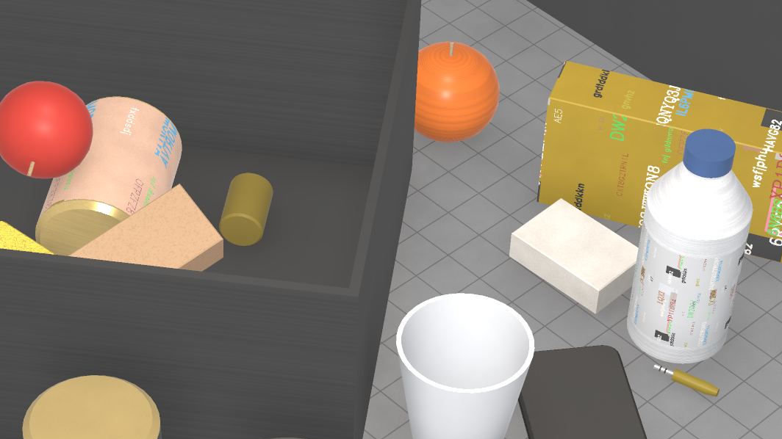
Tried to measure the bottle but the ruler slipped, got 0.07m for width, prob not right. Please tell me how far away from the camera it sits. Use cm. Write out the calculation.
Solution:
True span ~ 6.4 cm
Edges: (640, 235), (743, 256)
Span in the image = sqrt((743 - 640)**2 + (256 - 235)**2) = 105 px
Focal length ~ 2140 px
Depth = focal length * true span / span in the image = 2140 * 6.4 / 105 = 130.4 cm
